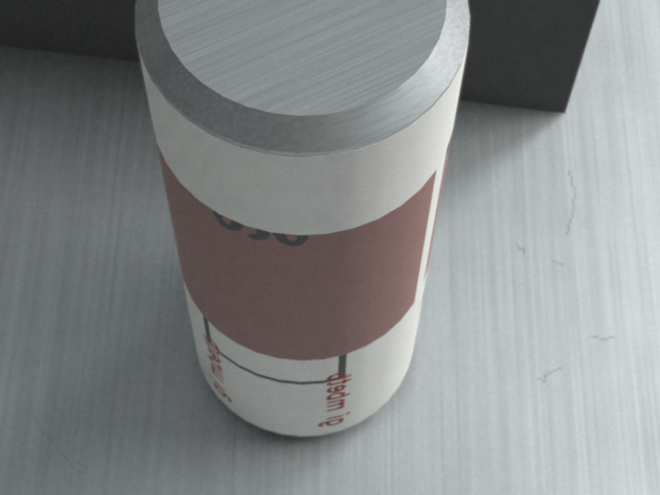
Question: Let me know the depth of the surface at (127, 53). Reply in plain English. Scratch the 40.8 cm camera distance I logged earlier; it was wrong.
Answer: Around 35.6 cm.

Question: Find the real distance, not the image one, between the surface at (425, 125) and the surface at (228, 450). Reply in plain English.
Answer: Looks like 13.1 cm.

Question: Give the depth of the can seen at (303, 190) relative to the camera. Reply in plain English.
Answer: The camera is 20.3 cm from the can seen at (303, 190).

